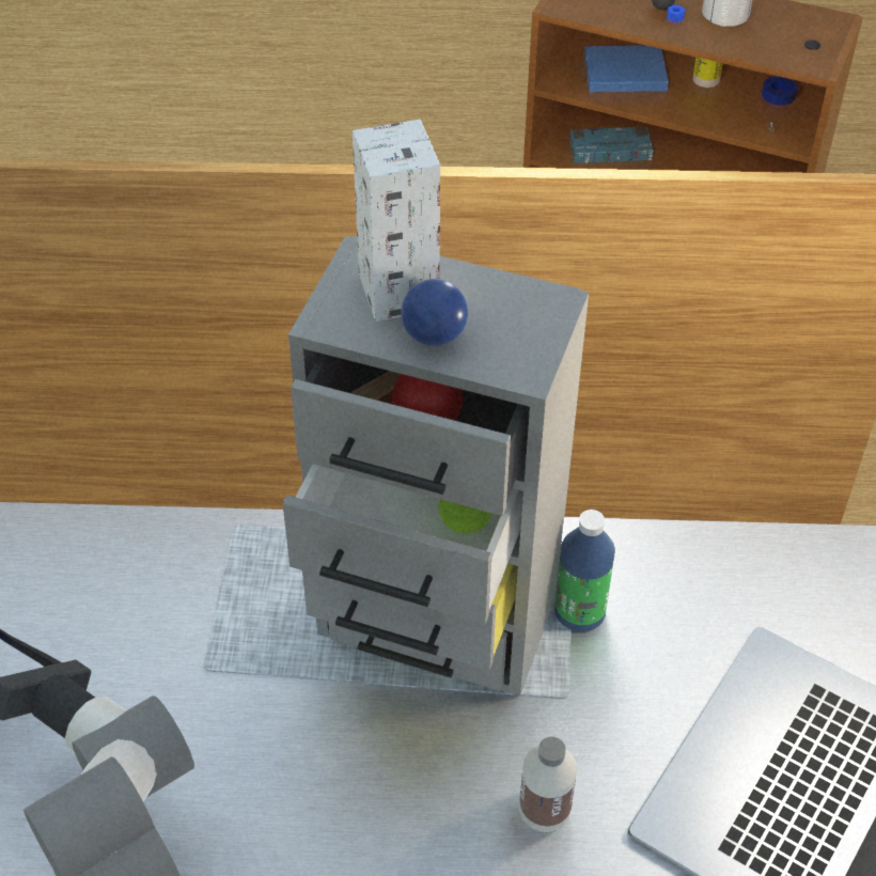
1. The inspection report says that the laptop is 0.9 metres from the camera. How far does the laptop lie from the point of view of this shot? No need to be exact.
0.9 metres.
